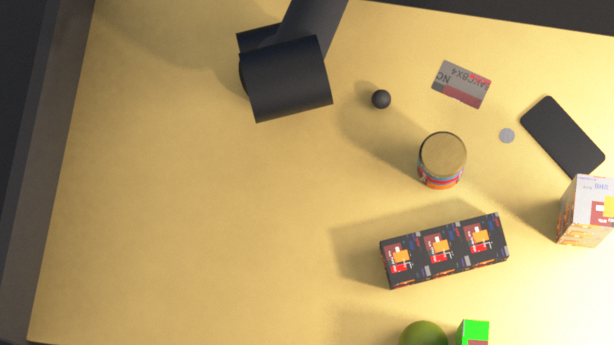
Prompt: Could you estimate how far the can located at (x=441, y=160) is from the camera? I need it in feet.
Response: around 7.6 ft

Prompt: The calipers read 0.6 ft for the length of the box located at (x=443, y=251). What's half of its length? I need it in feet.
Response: 0.3 ft

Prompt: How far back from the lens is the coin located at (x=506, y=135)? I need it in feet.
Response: around 7.7 ft

